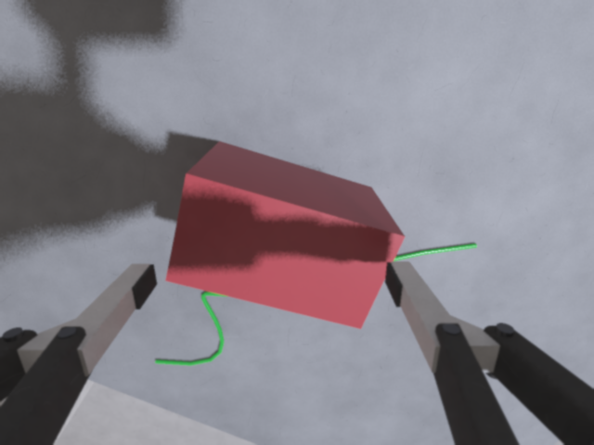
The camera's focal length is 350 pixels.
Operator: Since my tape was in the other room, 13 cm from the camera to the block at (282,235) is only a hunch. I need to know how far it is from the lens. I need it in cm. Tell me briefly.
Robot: The block at (282,235) sits 15.3 cm from the camera.
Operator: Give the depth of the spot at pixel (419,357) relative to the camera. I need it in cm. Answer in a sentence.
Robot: The distance from the camera to the spot at pixel (419,357) is 27.5 cm.
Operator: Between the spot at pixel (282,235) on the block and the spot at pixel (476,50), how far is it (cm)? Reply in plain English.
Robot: Straight-line distance, the spot at pixel (282,235) on the block to the spot at pixel (476,50): 14.7 cm.
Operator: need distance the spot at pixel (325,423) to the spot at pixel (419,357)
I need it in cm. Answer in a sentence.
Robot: A straight line from the spot at pixel (325,423) to the spot at pixel (419,357) would be 10.2 cm long.
